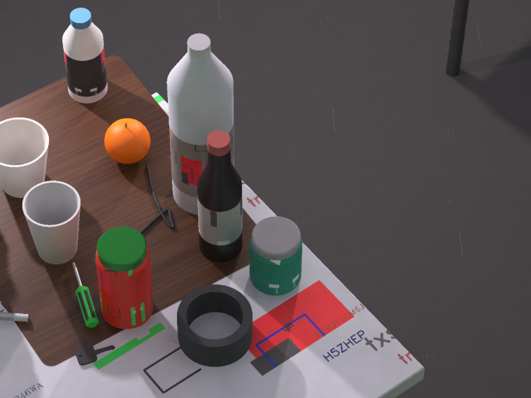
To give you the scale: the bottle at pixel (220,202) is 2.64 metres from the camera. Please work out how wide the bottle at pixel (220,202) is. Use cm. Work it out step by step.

Depth ≈ 264.0 cm (given)
Edges: (197, 196), (241, 196)
Apparent size = 241 − 197 = 44 px
Focal length ≈ 1890 px
True size = depth × apparent size / focal length = 264.0 × 44 / 1890 = 6.1 cm
